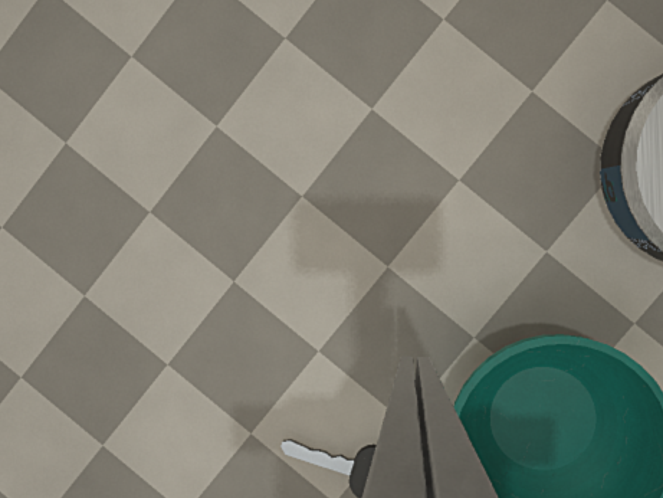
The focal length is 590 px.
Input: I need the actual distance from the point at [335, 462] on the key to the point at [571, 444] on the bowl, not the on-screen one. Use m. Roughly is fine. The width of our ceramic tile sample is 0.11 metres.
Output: 0.1 metres
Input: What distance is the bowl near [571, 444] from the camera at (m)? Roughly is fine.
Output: 0.25 metres
